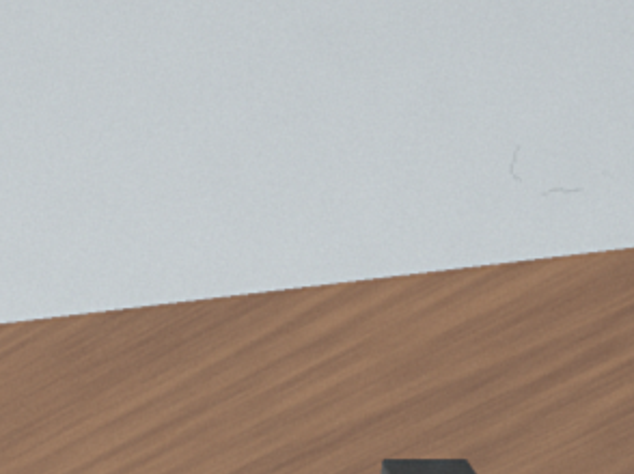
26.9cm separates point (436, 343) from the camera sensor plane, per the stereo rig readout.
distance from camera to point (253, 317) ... 25.8cm
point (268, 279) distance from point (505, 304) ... 7.1cm
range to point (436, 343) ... 26.9cm
